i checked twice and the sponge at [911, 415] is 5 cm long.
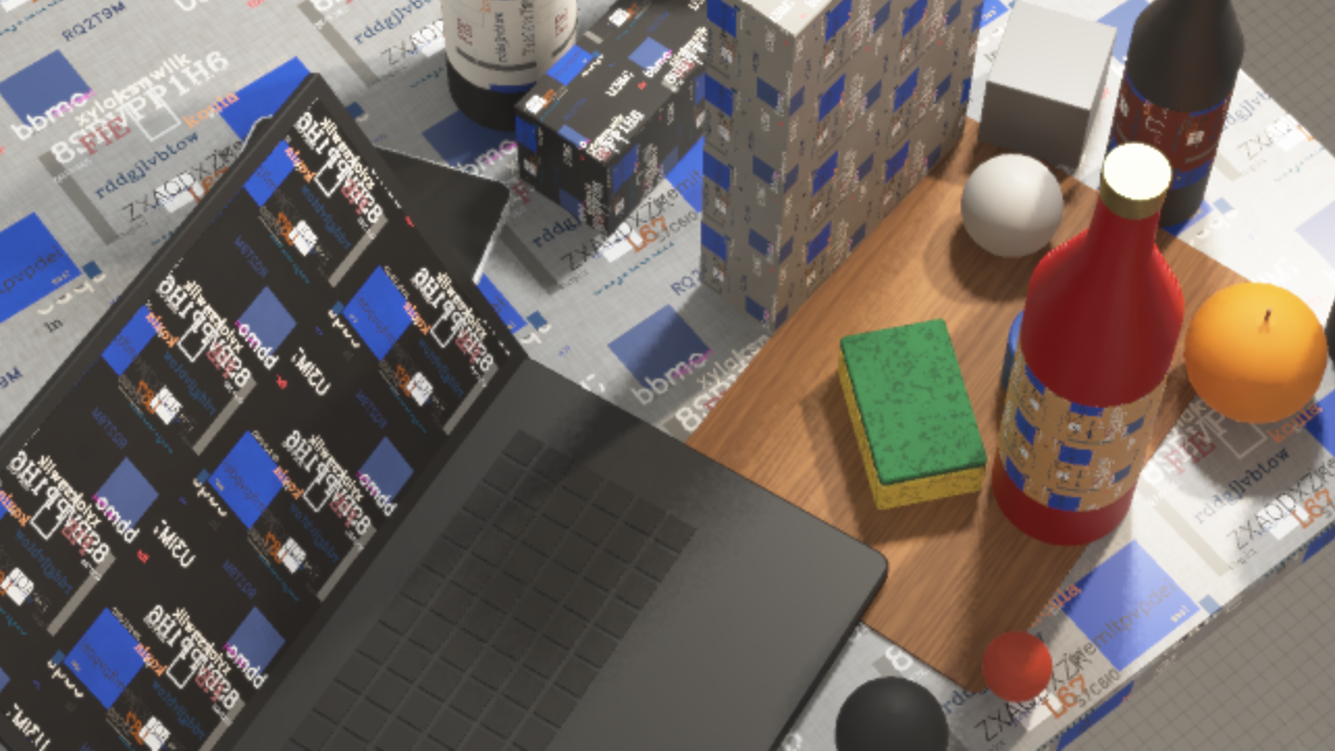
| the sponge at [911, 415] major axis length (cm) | 5 |
